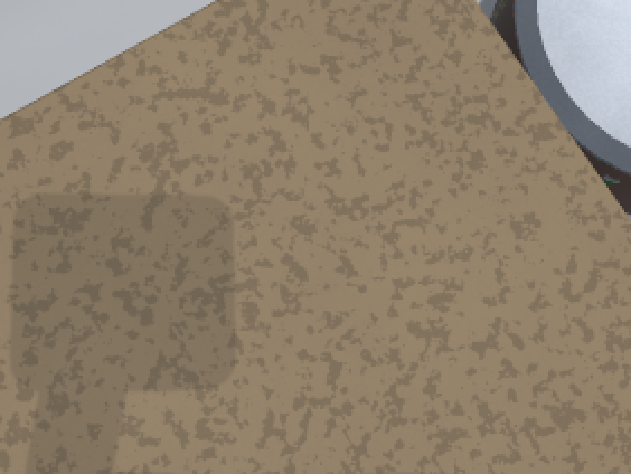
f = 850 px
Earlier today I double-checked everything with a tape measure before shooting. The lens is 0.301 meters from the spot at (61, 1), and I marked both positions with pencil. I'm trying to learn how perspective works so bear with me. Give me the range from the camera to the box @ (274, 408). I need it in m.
~0.217 meters
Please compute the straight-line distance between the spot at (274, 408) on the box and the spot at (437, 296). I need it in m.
~0.053 meters
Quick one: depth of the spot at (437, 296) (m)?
~0.227 meters
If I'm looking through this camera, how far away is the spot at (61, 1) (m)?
0.301 meters
